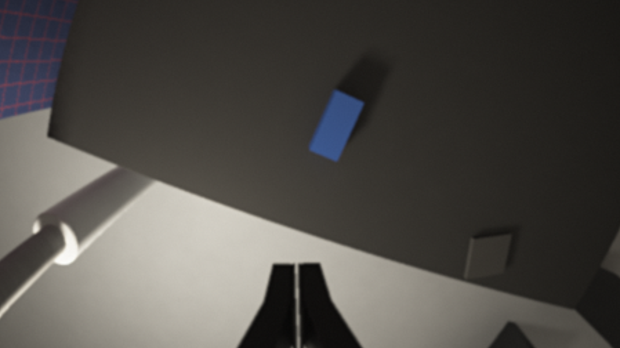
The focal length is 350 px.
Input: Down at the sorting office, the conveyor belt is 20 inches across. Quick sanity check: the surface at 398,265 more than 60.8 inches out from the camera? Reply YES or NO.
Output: NO.
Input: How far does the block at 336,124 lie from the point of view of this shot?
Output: Around 15.9 inches.
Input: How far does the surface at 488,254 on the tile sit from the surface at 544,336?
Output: approx 63.7 inches
